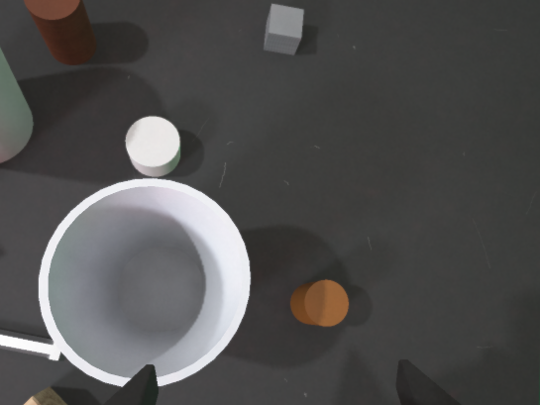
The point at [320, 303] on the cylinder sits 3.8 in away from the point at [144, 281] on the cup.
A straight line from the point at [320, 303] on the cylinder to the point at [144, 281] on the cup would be 3.8 in long.
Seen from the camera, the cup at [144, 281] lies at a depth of 10.4 in.
